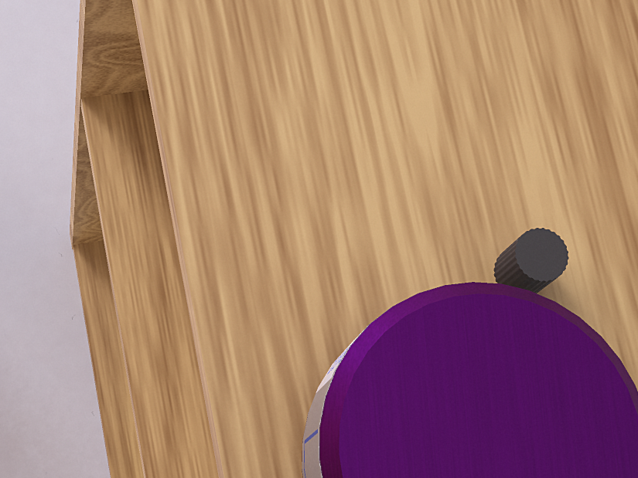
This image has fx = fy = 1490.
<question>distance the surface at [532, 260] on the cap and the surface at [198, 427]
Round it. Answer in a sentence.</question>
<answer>The distance is about 28 centimetres.</answer>
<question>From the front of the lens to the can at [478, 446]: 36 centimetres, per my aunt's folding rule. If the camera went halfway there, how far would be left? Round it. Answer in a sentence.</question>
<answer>That would be 18 centimetres.</answer>
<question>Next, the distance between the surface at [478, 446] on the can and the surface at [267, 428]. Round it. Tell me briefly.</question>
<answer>6 centimetres</answer>
